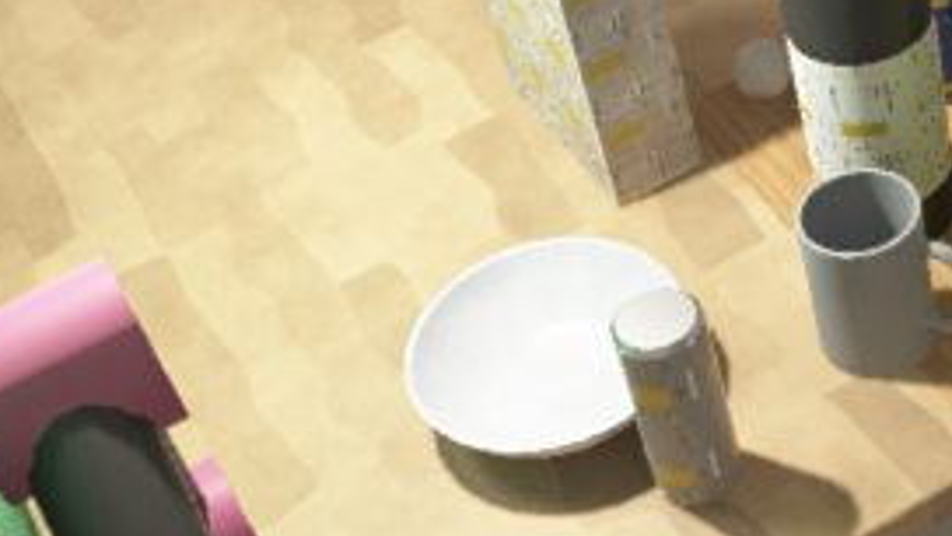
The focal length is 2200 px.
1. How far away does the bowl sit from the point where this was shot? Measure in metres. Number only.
1.38
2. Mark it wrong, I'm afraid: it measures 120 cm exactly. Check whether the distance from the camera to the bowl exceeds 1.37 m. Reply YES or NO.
NO
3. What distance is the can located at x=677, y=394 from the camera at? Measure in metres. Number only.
1.05
